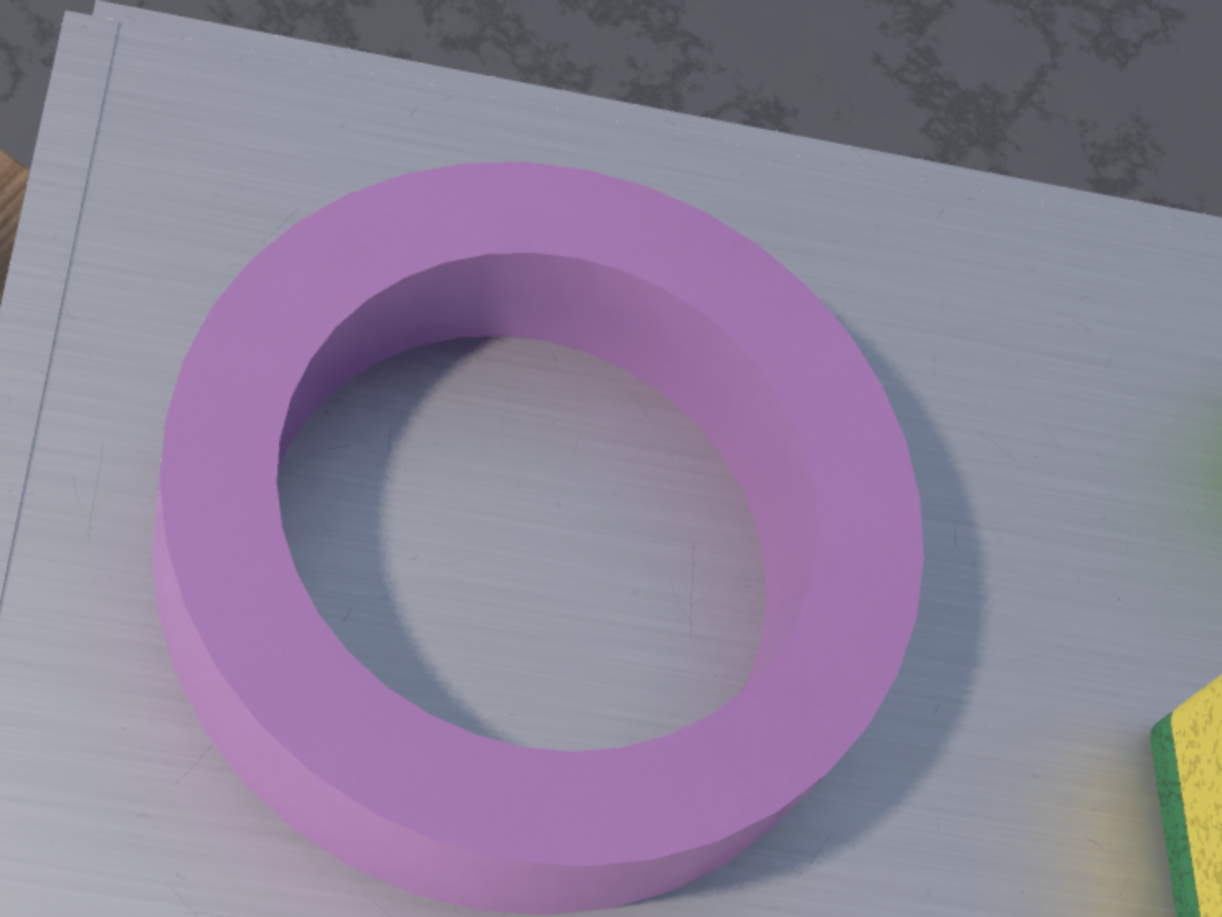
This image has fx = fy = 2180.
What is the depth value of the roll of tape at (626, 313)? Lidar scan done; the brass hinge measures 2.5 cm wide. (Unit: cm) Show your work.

True size: about 10.6 cm
Edge pixels: (157, 499), (920, 580)
Apparent size = sqrt((920 - 157)^2 + (580 - 499)^2) = 767 px
Distance = focal length * true size / apparent size = 2180 * 10.6 / 767 = 30.1 cm
